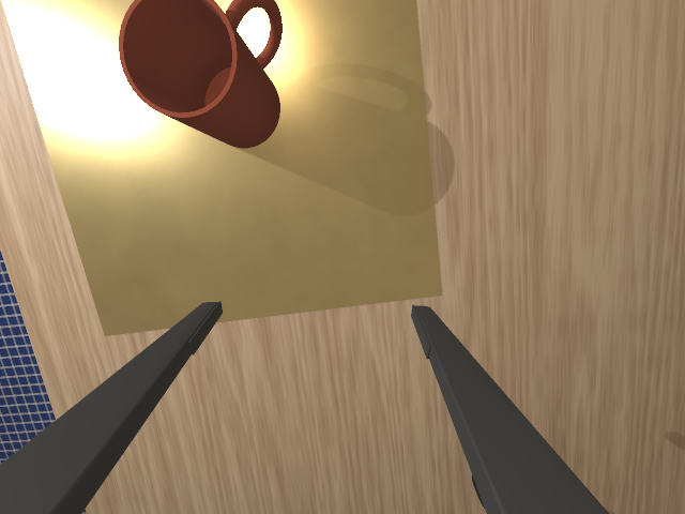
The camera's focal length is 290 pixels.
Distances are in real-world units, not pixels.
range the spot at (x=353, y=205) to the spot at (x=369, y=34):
15.7 cm
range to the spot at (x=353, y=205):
29.6 cm
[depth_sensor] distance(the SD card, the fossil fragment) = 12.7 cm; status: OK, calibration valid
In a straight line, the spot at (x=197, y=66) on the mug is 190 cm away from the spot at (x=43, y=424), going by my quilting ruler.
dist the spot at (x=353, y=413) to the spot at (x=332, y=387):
4.6 cm
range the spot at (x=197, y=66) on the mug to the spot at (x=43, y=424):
190 cm
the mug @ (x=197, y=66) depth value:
27.1 cm
